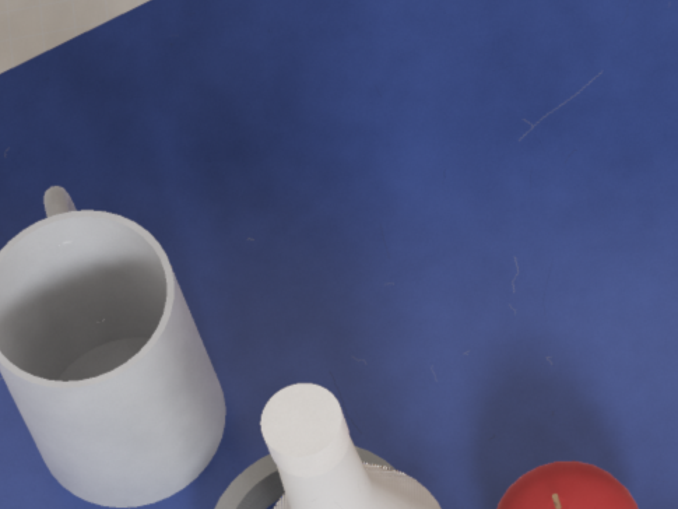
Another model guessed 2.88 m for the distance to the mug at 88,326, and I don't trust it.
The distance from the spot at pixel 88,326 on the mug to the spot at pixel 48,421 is 0.09 m.
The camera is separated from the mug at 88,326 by 2.28 m.
